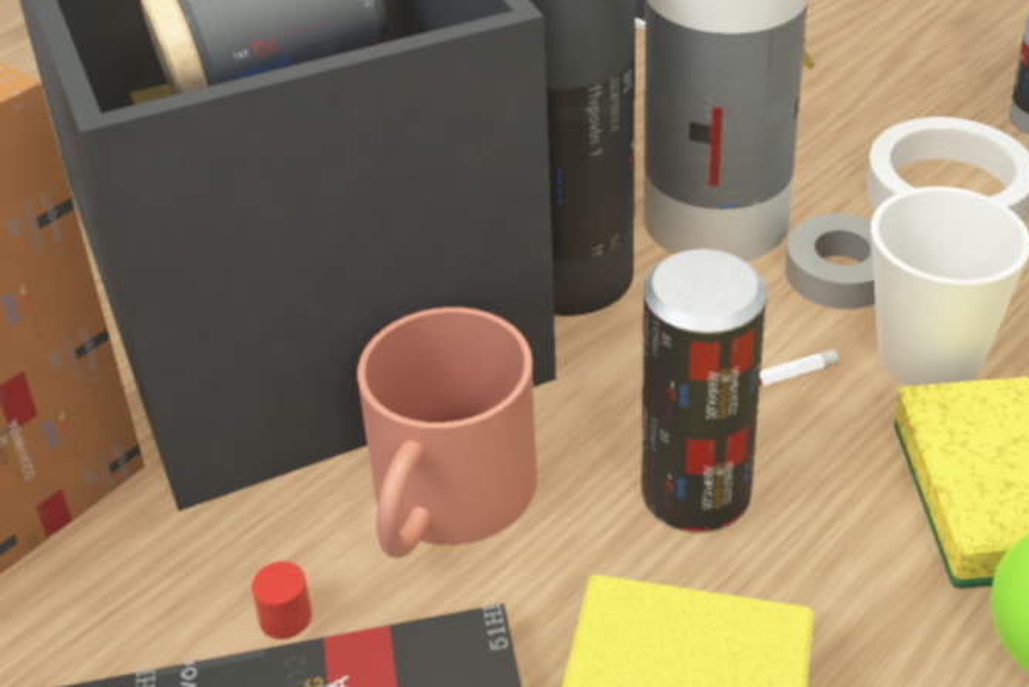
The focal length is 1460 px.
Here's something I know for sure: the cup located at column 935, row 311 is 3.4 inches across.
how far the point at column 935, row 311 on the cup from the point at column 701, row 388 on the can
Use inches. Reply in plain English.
The point at column 935, row 311 on the cup and the point at column 701, row 388 on the can are 7.5 inches apart.
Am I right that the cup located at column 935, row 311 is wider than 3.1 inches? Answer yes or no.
yes
